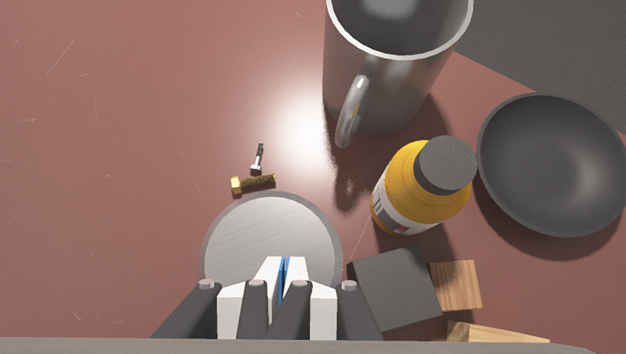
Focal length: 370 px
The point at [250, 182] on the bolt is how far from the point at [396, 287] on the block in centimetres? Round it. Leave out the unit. 13
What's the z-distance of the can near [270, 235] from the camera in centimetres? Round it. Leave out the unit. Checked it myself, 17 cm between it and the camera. 17
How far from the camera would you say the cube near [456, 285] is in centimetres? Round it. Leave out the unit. 25
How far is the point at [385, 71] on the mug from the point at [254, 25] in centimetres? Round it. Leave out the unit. 18
